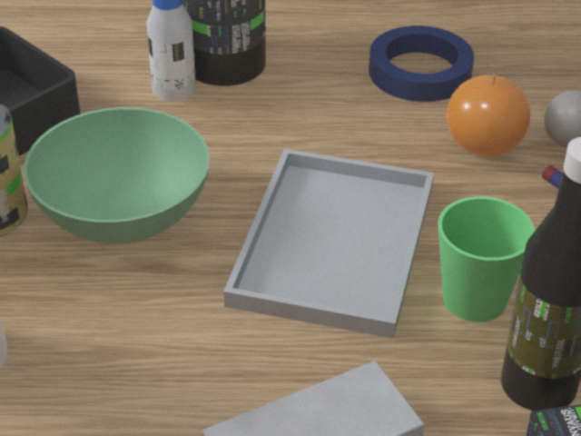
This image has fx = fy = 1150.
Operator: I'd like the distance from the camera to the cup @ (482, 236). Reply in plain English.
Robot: Somewhere near 96.9 cm.
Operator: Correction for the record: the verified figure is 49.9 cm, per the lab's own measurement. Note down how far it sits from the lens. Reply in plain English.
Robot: 49.9 cm from the camera.
